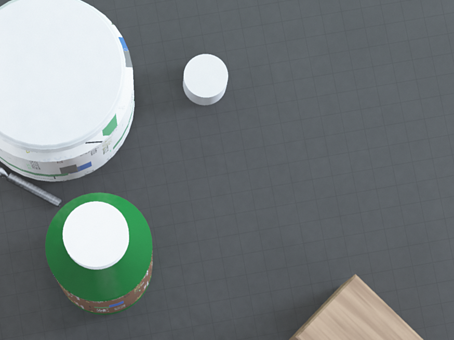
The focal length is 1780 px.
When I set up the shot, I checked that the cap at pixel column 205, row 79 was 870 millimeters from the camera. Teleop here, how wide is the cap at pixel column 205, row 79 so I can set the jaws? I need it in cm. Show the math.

Depth = 87.0 cm (from the question)
Edges: (184, 76), (226, 83)
Span in pixels = sqrt((226 - 184)^2 + (83 - 76)^2) = 43 px
Physical span = depth * span in pixels / focal length = 87.0 * 43 / 1780 = 2.1 cm
